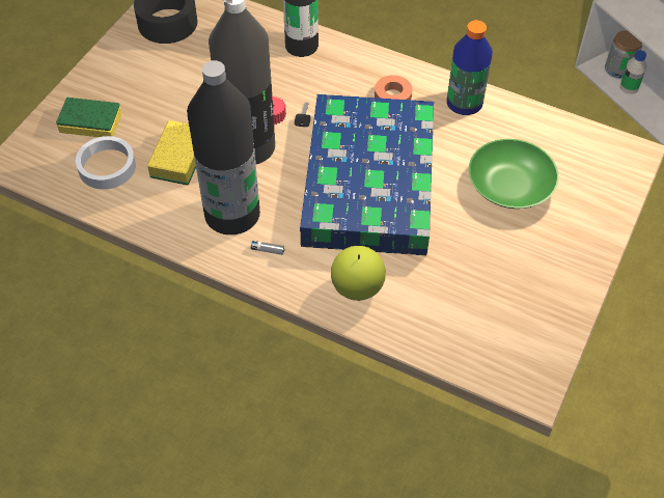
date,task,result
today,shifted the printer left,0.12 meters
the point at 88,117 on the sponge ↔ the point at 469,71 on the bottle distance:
0.6 meters
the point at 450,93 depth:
1.6 meters
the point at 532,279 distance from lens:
1.5 meters
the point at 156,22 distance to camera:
1.7 meters
